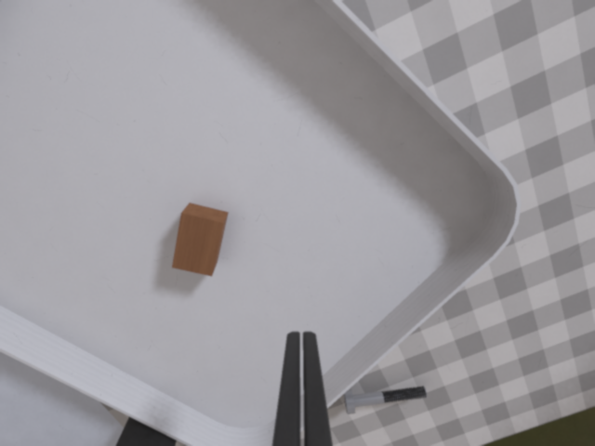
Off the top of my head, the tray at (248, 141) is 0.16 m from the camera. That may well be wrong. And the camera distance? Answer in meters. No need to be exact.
0.18 m.

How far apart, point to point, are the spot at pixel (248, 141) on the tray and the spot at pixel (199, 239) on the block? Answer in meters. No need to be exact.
0.06 m.

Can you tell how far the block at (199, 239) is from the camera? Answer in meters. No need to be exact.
0.18 m.

